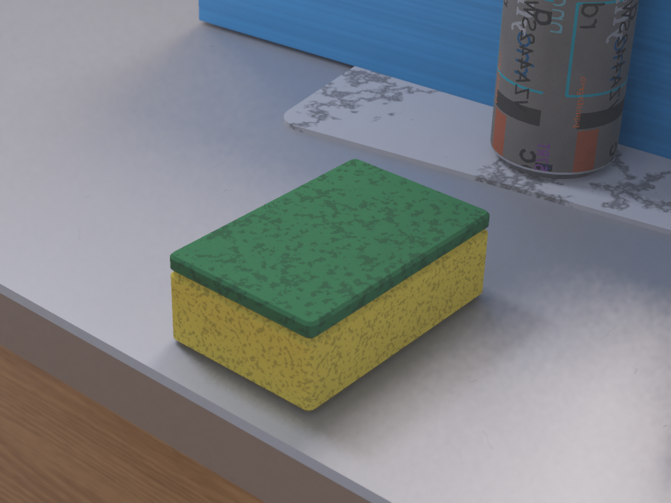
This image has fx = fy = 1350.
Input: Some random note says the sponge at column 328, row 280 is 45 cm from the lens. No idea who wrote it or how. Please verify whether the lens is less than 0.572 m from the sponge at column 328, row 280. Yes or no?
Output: Yes
